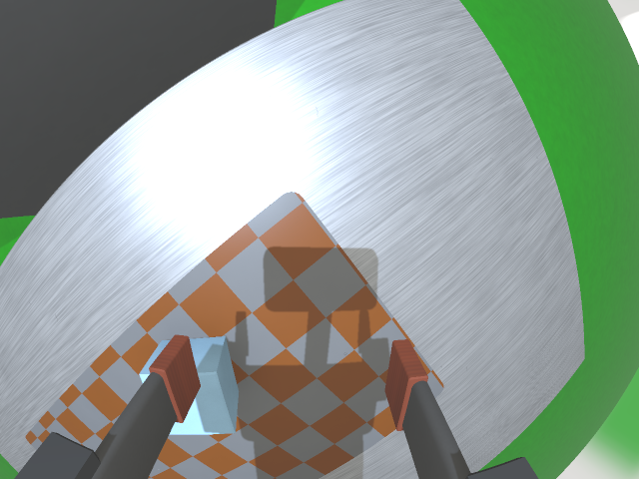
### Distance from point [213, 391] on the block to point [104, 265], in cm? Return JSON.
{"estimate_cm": 13}

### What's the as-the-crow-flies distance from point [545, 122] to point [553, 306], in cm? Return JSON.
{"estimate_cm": 133}

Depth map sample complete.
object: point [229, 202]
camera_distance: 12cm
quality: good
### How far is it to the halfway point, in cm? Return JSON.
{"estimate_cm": 6}

